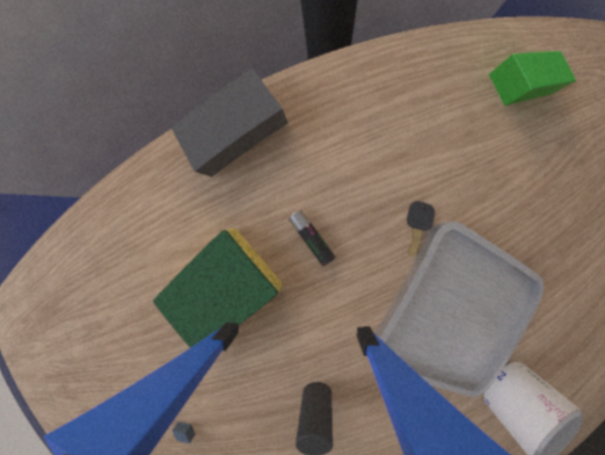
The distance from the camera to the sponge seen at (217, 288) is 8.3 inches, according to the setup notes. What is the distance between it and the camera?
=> No need to estimate: it's 8.3 inches.
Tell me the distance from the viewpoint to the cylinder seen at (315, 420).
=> The camera is 7 inches from the cylinder seen at (315, 420).
